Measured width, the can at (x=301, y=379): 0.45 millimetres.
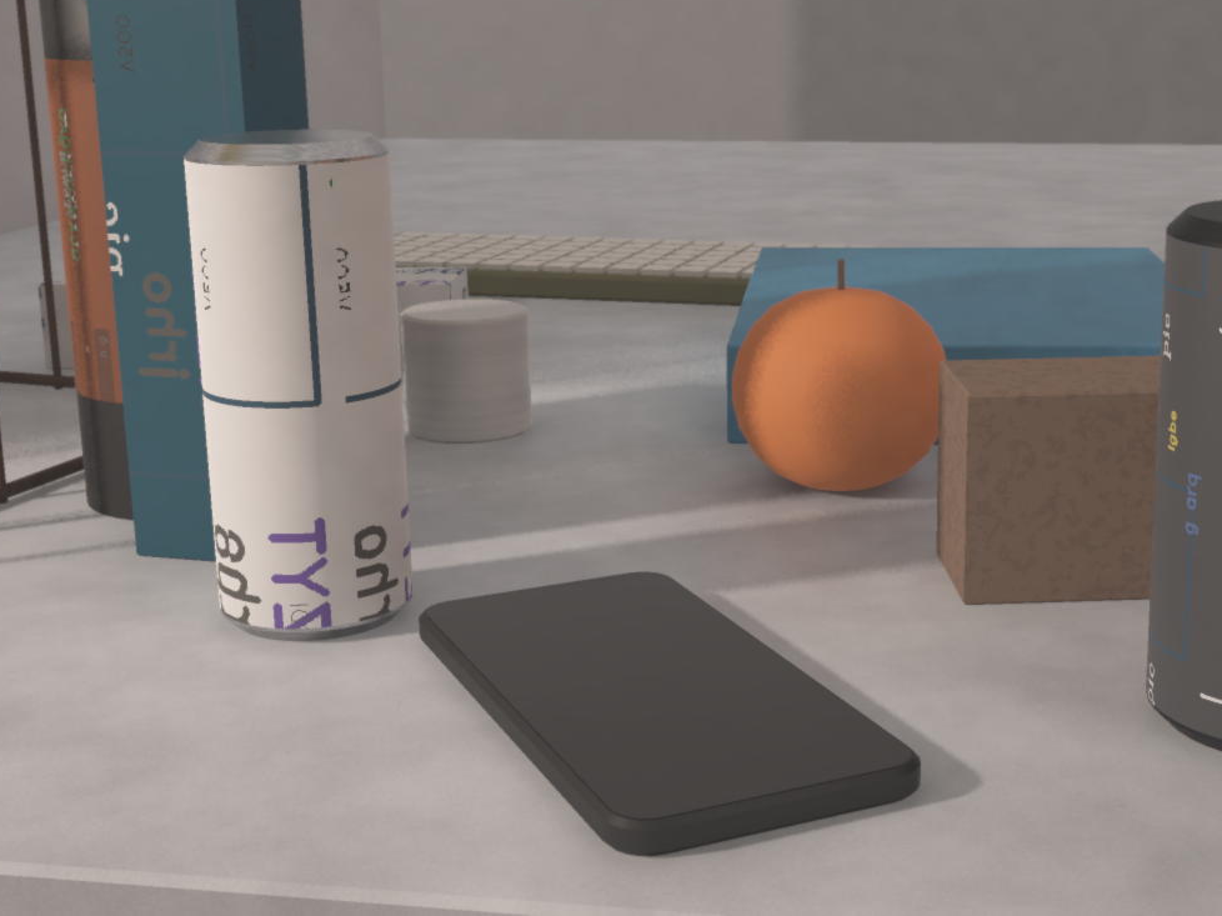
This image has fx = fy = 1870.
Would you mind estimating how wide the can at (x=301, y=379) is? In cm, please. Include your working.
0.45 millimetres can't be right, so I'll go by the picture.
Distance ~ 50.2 cm
Edge pixels: (203, 390), (400, 379)
Span in pixels = sqrt((400 - 203)**2 + (390 - 379)**2) = 197 px
True span = distance * span in pixels / focal length = 50.2 * 197 / 1870 = 5.3 cm
